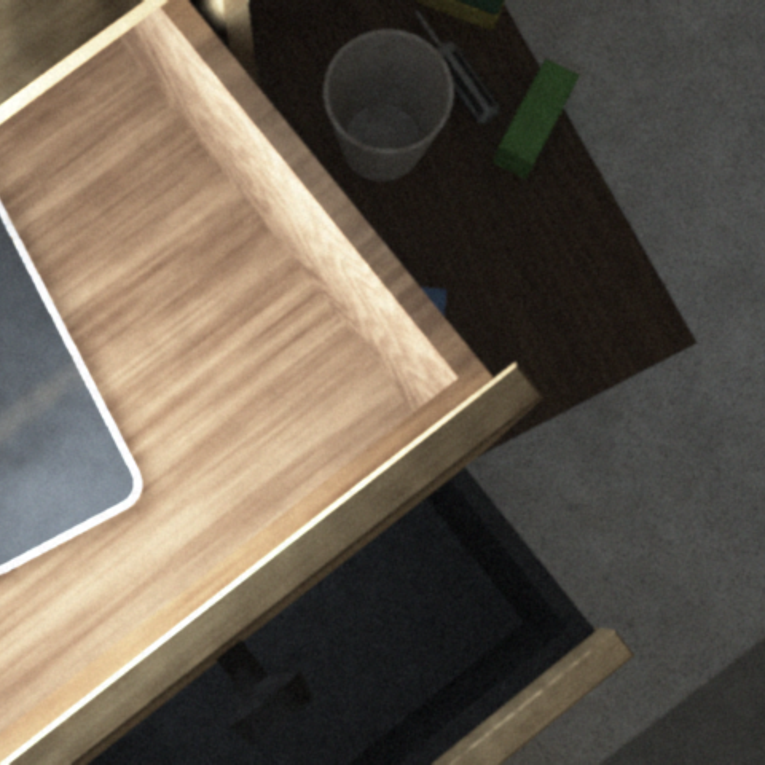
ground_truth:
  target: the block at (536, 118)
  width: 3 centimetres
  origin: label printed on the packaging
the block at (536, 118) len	9 centimetres
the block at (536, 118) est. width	3 centimetres
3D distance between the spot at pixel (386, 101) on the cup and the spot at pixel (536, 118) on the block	12 centimetres
